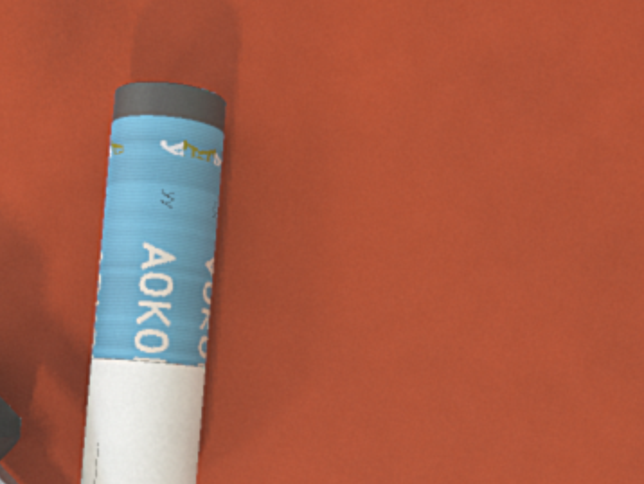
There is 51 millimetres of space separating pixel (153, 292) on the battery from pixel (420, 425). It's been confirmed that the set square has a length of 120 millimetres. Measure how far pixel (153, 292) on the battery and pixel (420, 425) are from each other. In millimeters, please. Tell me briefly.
It comes to 51 millimetres.
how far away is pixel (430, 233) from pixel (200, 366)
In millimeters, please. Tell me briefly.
I get 46 millimetres.
